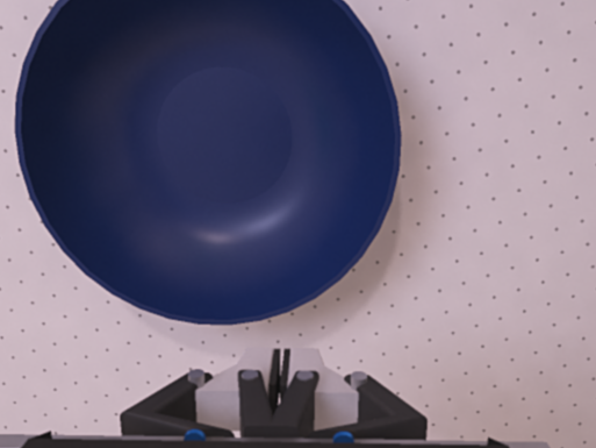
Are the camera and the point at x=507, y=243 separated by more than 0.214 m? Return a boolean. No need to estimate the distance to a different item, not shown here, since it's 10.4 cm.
True
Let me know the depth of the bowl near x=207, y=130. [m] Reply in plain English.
Roughly 0.288 m from the viewpoint.
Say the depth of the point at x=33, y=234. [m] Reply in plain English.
Roughly 0.314 m.
